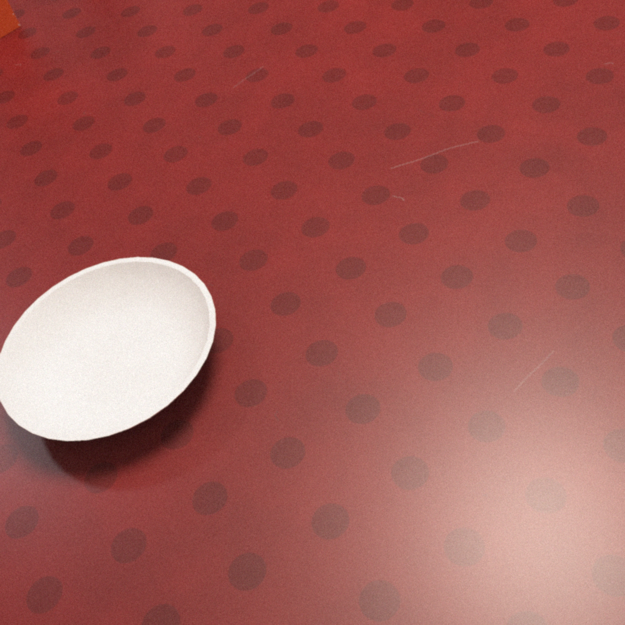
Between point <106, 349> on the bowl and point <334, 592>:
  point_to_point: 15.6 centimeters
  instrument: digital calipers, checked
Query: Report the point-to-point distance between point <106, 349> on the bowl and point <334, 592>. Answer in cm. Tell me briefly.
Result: 15.6 centimetres, as you mentioned.
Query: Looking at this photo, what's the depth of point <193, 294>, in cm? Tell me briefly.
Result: 36.7 centimetres.
